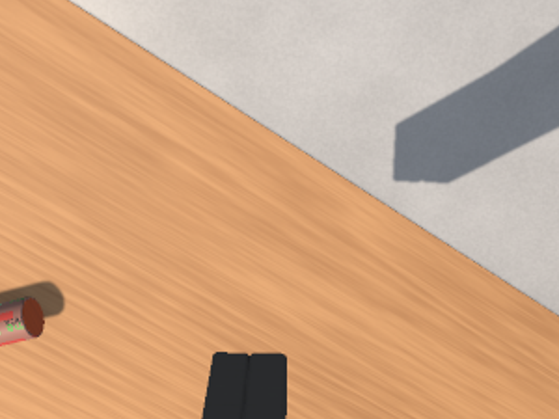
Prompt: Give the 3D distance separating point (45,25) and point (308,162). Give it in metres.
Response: 0.063 metres.

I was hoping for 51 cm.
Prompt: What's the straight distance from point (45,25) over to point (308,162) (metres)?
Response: 0.063 metres.

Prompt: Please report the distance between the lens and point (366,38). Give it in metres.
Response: 0.168 metres.

